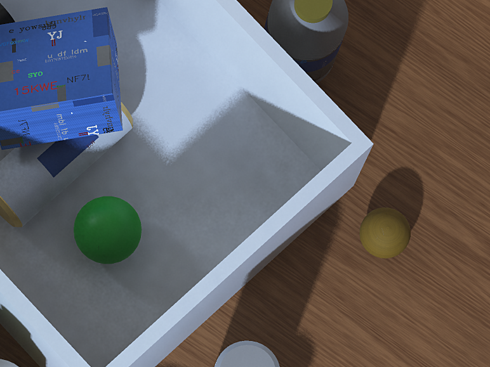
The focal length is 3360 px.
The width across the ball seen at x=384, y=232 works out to 0.04 m.
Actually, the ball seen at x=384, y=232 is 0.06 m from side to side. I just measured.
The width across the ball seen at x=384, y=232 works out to 0.06 m.
